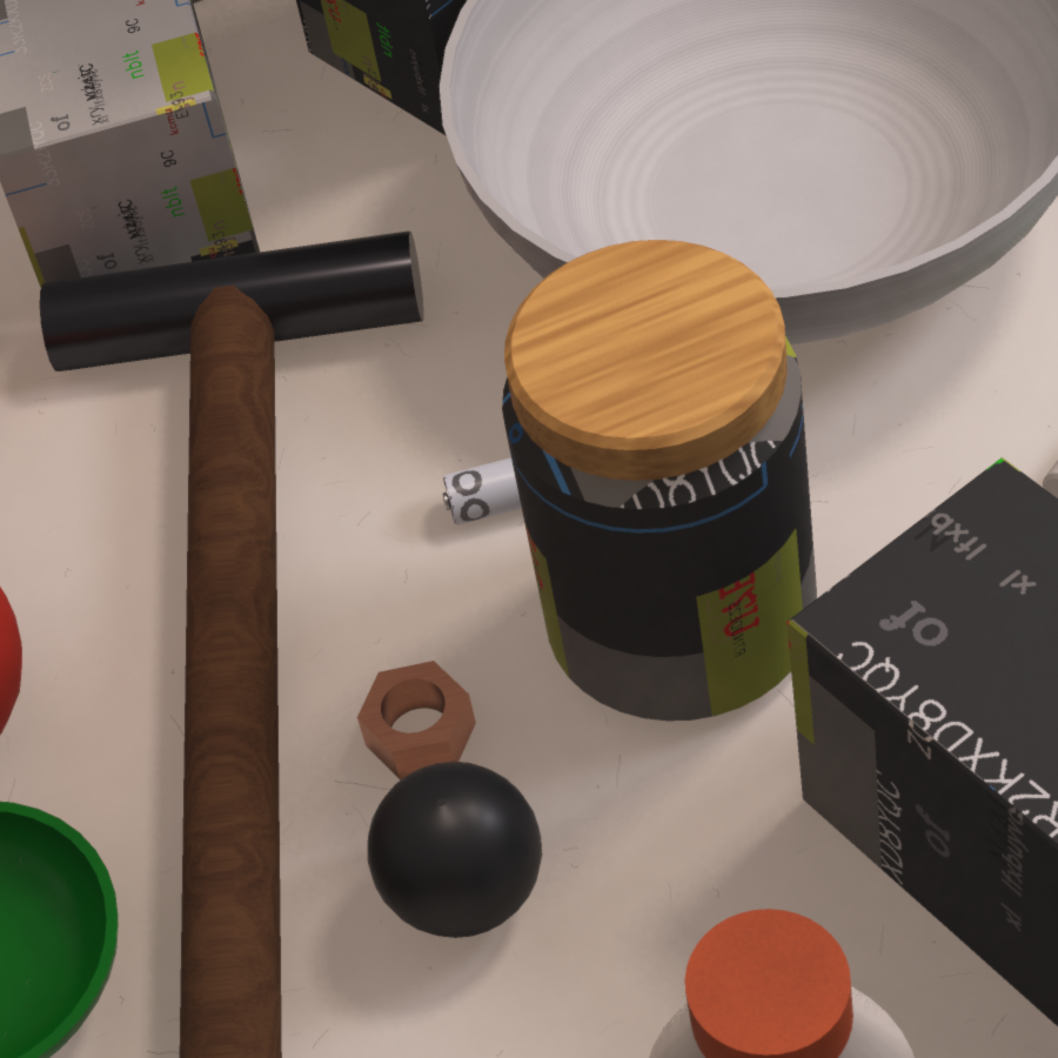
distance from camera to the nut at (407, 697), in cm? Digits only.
73.1

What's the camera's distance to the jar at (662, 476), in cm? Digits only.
64

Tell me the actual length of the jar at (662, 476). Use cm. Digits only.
12.5

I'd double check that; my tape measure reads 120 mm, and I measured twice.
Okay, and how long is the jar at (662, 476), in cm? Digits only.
12

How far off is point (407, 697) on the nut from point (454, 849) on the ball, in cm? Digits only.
7.5

